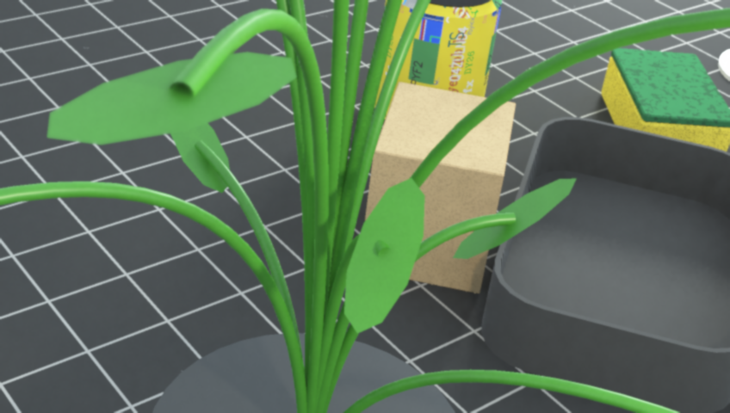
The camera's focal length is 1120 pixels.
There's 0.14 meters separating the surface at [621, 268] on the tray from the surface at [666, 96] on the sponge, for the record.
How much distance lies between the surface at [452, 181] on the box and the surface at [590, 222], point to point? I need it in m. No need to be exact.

About 0.12 meters

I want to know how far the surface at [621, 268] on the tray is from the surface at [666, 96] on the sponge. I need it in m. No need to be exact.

0.14 meters

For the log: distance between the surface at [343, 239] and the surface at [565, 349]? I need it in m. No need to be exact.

About 0.22 meters

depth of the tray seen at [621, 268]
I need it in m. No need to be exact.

About 0.56 meters

